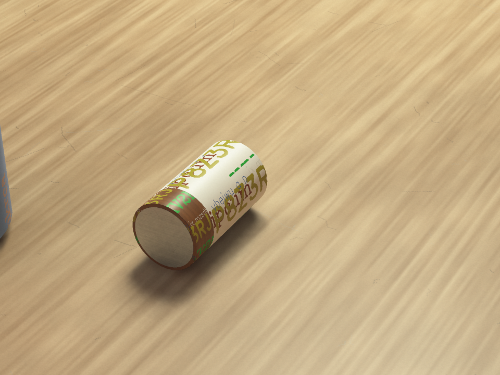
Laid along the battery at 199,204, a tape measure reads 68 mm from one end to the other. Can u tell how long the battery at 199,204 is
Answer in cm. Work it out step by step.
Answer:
Physical size = 6.8 cm (given)
Answer: 6.8 cm
